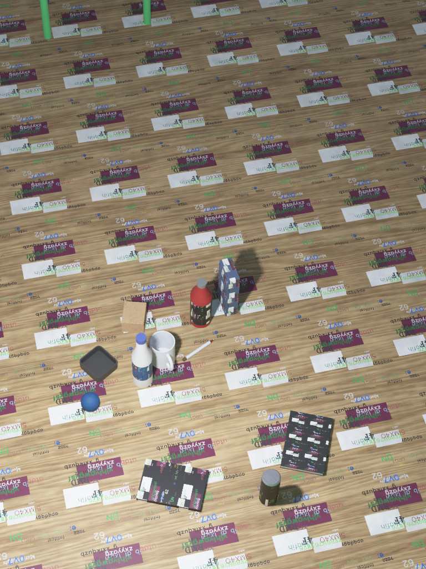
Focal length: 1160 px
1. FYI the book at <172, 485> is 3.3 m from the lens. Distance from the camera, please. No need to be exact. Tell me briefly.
Measured from the camera, the book at <172, 485> is 3.3 m away.
